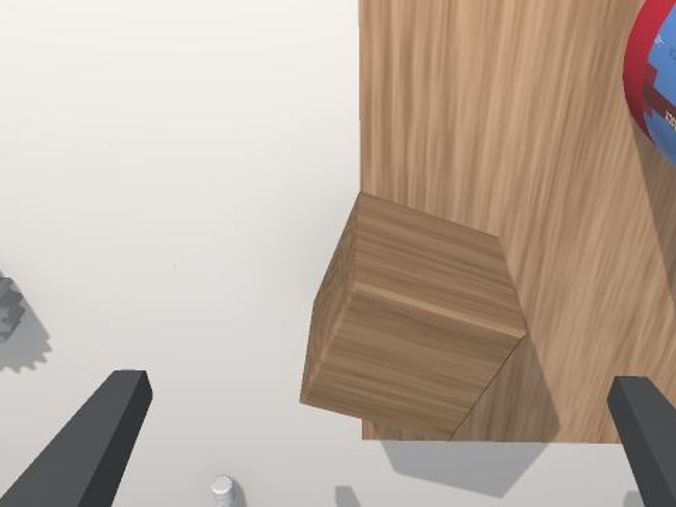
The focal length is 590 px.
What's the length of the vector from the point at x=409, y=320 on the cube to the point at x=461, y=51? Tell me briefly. They're about 74 millimeters apart.
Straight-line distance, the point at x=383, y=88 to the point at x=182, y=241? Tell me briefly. I get 86 millimeters.
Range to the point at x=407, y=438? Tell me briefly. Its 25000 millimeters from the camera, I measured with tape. Roughly 255 millimeters. The 25000 millimeters figure must have the wrong number or unit.
